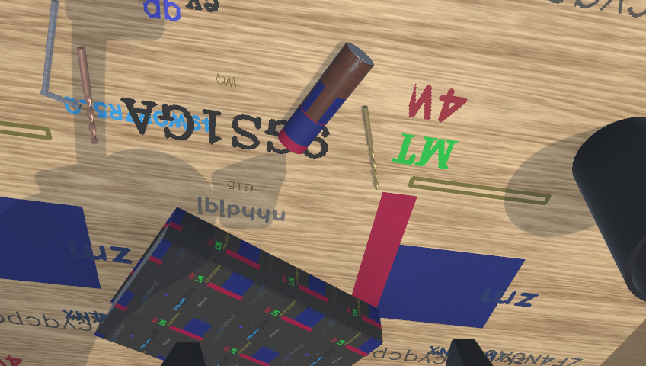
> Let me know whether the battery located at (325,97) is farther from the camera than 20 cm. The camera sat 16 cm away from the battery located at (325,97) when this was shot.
no
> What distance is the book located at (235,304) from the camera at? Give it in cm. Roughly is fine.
22 cm
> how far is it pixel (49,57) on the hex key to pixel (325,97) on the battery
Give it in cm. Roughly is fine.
11 cm
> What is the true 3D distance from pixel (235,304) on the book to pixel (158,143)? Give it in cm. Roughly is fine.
9 cm
